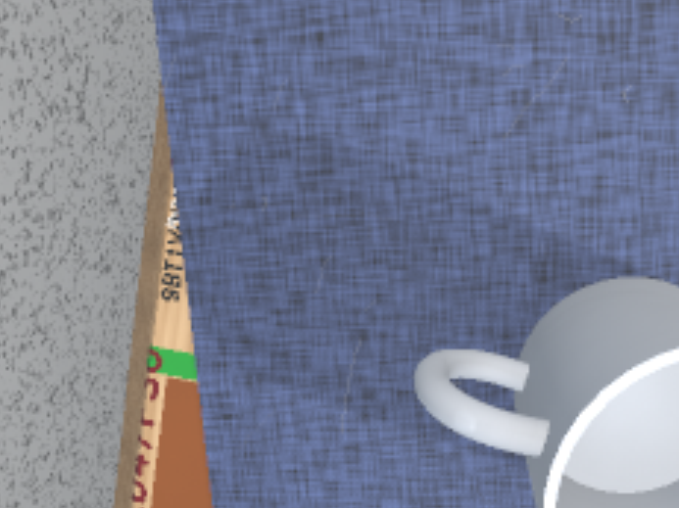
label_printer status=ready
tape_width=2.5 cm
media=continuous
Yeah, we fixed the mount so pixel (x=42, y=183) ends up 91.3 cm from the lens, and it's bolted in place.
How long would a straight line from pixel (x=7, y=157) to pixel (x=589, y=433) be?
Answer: 72.4 cm
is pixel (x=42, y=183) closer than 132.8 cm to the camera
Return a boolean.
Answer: true
